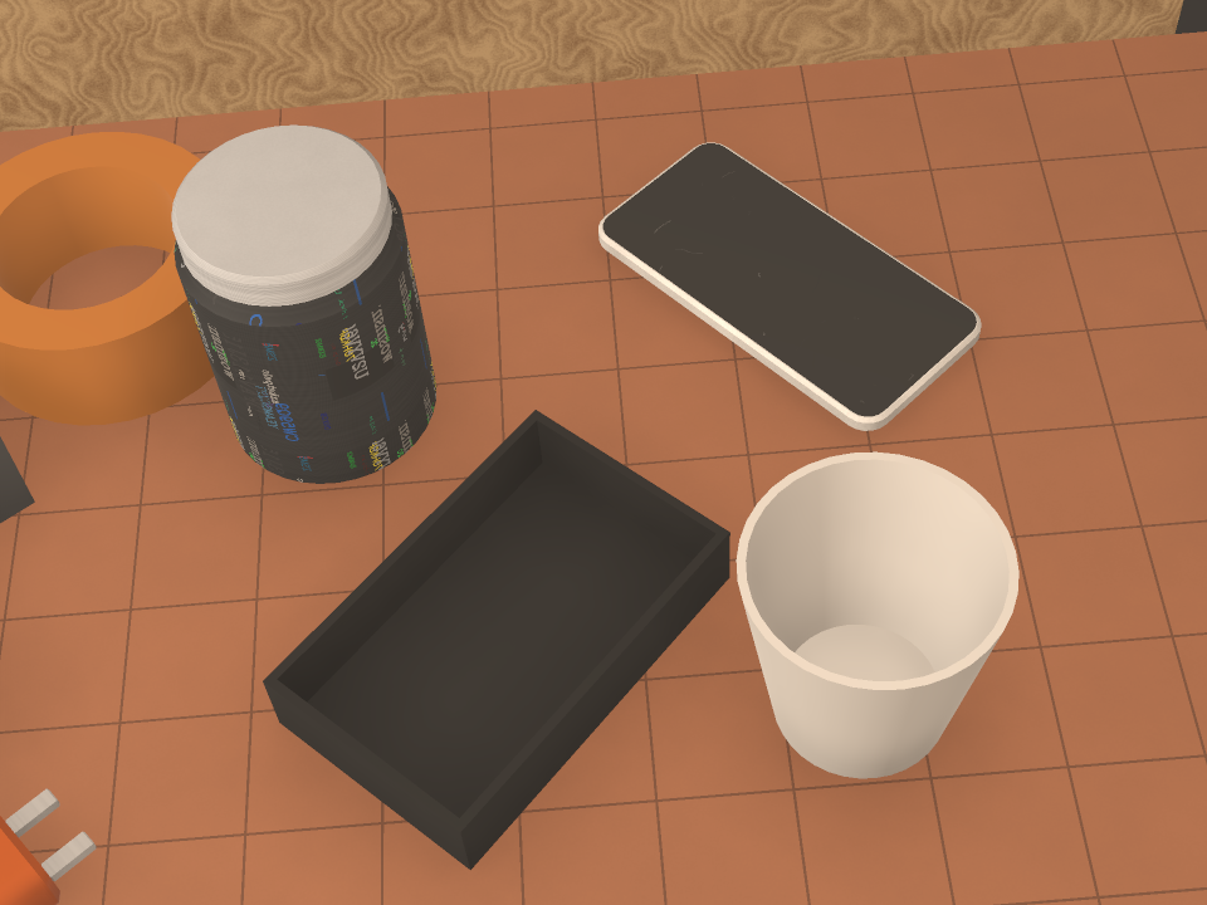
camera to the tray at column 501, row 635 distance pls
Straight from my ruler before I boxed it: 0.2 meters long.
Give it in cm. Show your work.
Physical span ~ 20.0 cm (given)
Edge pixels: (359, 784), (634, 472)
Span in the image = sqrt((634 - 359)**2 + (784 - 472)**2) = 416 px
Focal length ~ 1880 px
Distance = focal length * physical span / span in the image = 1880 * 20.0 / 416 = 90.4 cm
